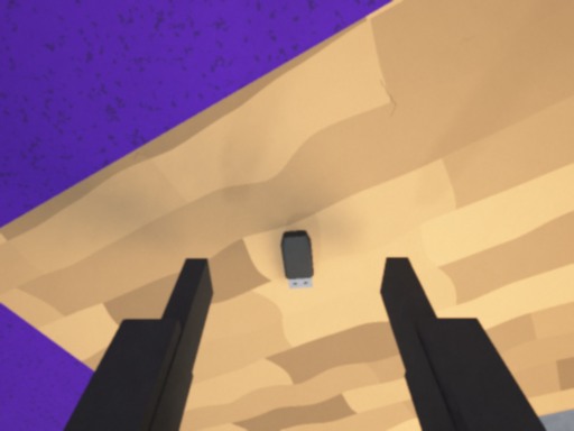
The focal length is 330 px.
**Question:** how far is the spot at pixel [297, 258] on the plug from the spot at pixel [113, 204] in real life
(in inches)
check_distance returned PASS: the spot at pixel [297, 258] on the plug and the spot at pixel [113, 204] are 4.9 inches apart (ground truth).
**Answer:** 4.9 inches

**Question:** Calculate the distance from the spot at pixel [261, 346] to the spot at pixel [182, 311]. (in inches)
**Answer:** 5.7 inches

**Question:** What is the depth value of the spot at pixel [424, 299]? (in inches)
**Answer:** 6.5 inches

